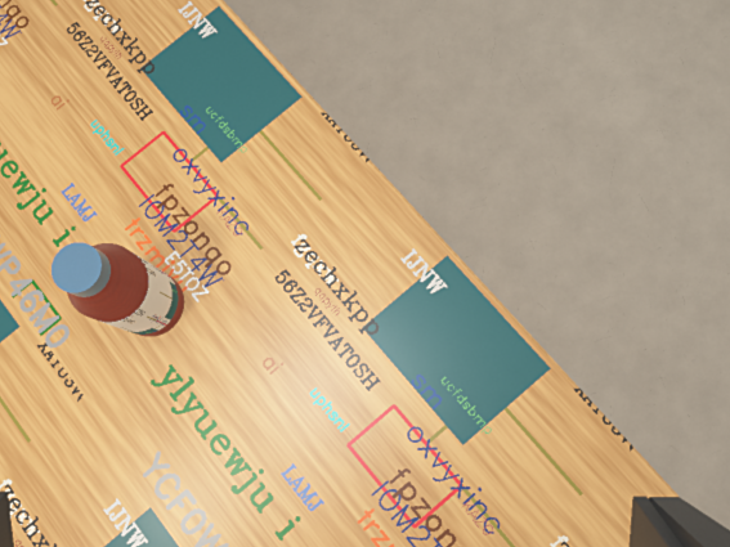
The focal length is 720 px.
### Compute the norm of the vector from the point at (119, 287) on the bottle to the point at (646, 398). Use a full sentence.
Measured in 3D, the distance from the point at (119, 287) on the bottle to the point at (646, 398) is 42.1 inches.

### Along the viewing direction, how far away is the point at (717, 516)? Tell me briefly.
The point at (717, 516) sits 47.9 inches from the camera.

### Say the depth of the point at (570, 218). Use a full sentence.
Along the camera's viewing axis, the point at (570, 218) is 52.7 inches out.

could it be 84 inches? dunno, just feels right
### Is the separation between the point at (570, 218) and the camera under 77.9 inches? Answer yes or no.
Yes

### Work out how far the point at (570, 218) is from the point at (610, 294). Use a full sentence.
The distance from the point at (570, 218) to the point at (610, 294) is 6.2 inches.

